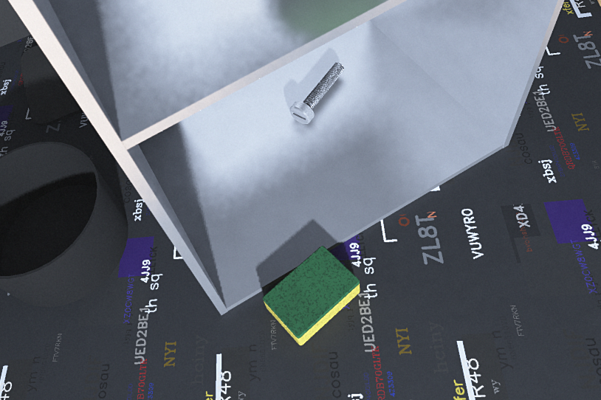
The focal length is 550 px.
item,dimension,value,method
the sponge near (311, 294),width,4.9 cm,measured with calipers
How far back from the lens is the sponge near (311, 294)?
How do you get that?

Real size = 4.9 cm, as given
Endpoints: (292, 272), (332, 316)
Apparent size = √((332 − 292)² + (316 − 272)²) = 59 px
Distance = focal length × real size / apparent size = 550 × 4.9 / 59 = 45.7 cm
